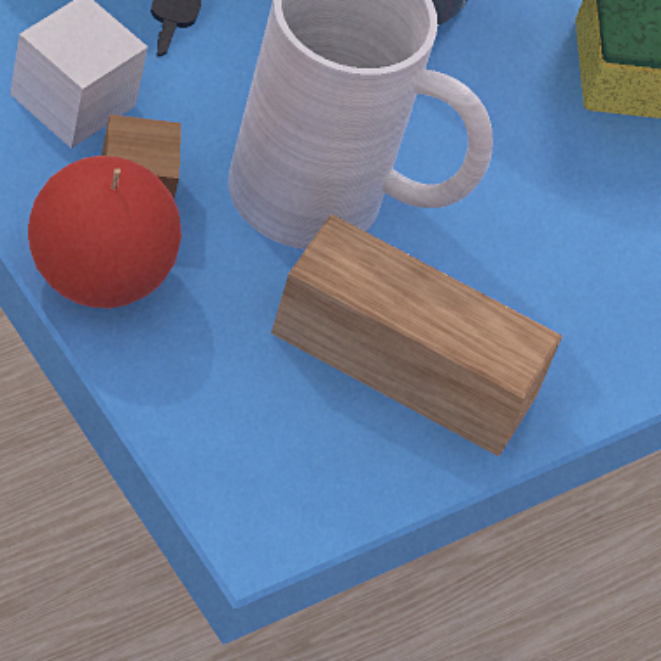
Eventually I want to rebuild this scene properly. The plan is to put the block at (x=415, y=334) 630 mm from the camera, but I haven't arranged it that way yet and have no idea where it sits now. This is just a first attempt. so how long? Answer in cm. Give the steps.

Distance from the camera ≈ 114.3 cm
Edges: (292, 267), (534, 398)
Size in pixels = sqrt((534 - 292)^2 + (398 - 267)^2) = 275 px
Focal length ≈ 2940 px
Real size = distance from the camera * size in pixels / focal length = 114.3 * 275 / 2940 = 10.7 cm
